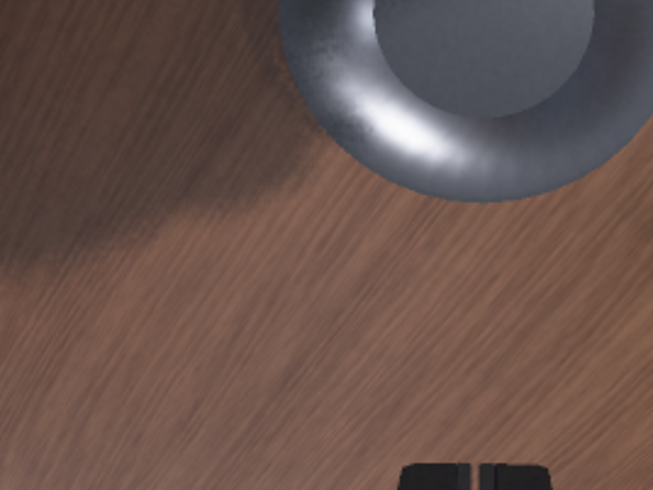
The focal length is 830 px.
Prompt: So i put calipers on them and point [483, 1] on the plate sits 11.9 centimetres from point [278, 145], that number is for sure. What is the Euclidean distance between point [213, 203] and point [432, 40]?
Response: 13.7 centimetres

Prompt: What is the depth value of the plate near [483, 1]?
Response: 34.6 centimetres

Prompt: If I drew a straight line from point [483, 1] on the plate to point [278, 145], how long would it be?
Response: 11.9 centimetres

